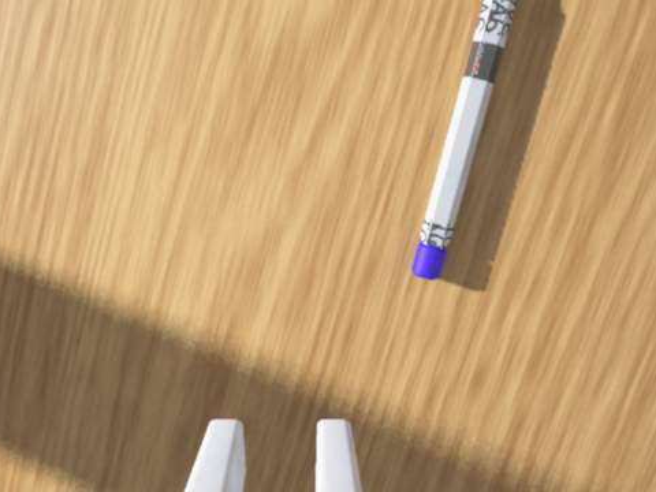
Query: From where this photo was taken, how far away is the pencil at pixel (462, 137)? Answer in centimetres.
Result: 19.5
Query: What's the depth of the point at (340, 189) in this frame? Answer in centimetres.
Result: 21.3
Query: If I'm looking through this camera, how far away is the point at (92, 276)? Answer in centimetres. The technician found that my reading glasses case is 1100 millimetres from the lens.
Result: 23.4
